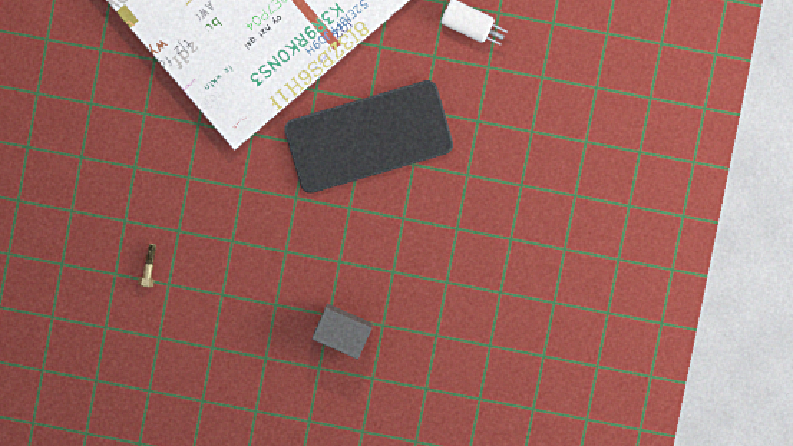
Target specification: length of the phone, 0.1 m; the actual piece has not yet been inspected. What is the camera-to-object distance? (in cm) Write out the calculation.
True size ≈ 14.5 cm
Edges: (292, 159), (444, 114)
Apparent size = sqrt((444 - 292)^2 + (159 - 114)^2) = 159 px
Focal length ≈ 2600 px
Depth = focal length * true size / apparent size = 2600 * 14.5 / 159 = 237.1 cm
